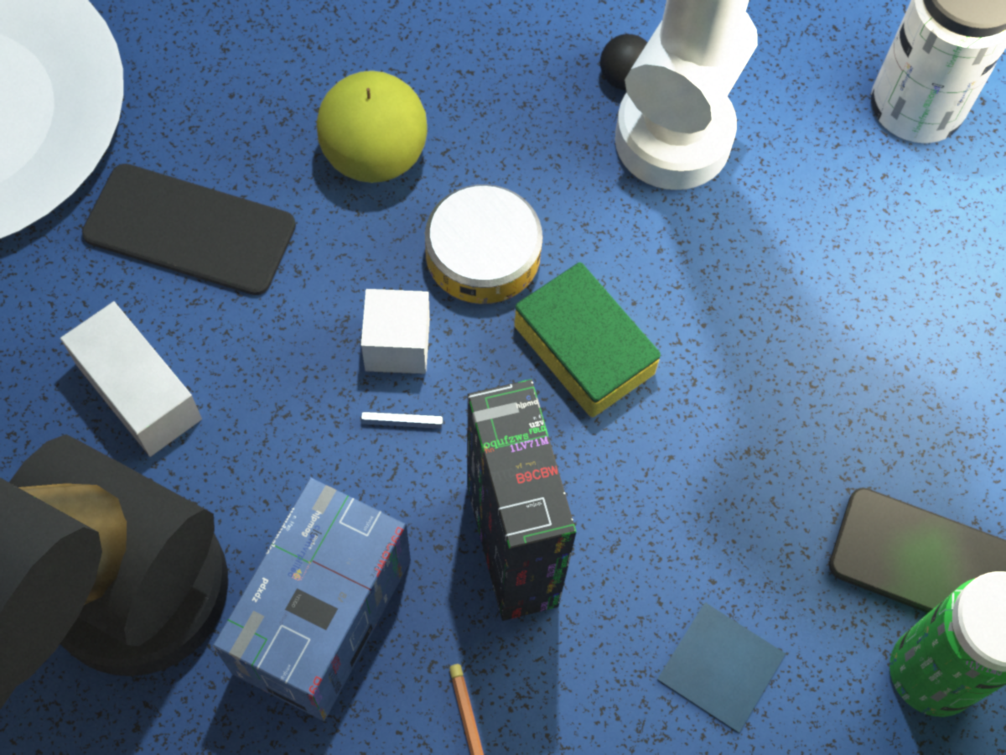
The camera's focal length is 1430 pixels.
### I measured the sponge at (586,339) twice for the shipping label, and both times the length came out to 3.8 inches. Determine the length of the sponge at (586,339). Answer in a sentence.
The true length of the sponge at (586,339), not its pixel size, is 3.8 inches.

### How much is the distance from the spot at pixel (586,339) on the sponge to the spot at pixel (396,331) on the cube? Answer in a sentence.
The direct distance between the spot at pixel (586,339) on the sponge and the spot at pixel (396,331) on the cube works out to 5.2 inches.

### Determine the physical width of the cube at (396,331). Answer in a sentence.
The true width of the cube at (396,331) is 1.8 inches.

